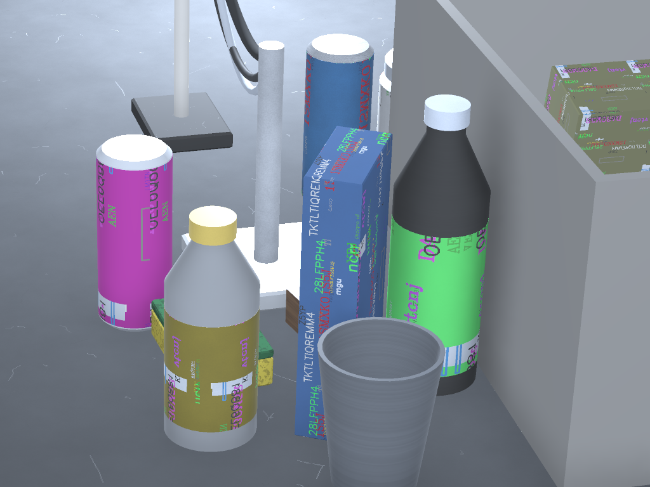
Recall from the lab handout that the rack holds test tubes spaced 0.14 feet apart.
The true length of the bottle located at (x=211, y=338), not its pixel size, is 0.5 feet.
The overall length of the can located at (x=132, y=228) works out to 0.5 feet.
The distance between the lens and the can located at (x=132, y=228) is 4.7 feet.
